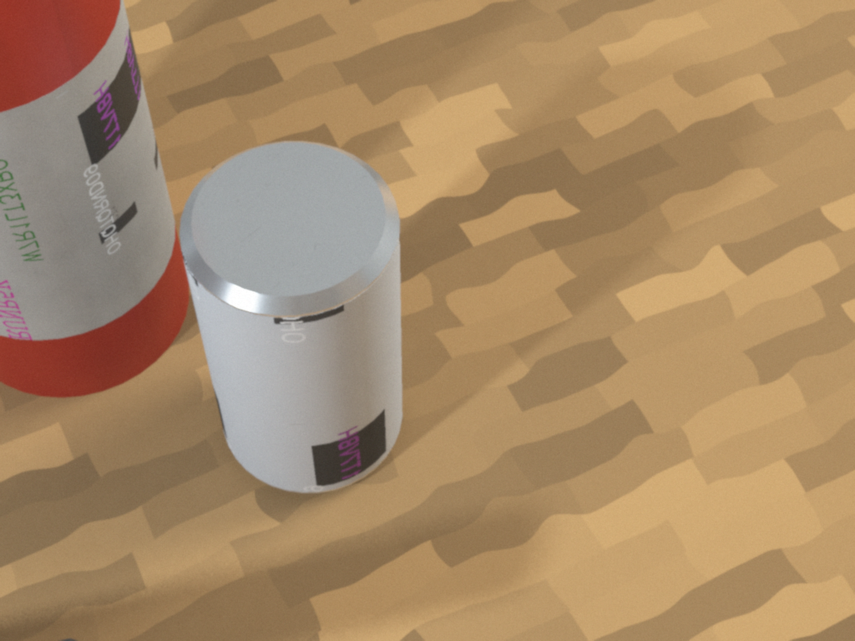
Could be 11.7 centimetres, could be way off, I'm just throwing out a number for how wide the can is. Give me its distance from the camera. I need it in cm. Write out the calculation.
Actual span ≈ 6.4 cm
Edge pixels: (197, 318), (400, 315)
Span in pixels = √((400 - 197)² + (318 - 315)²) = 203 px
Focal length ≈ 1410 px
Depth = focal length × actual span / span in pixels = 1410 × 6.4 / 203 = 44.5 cm
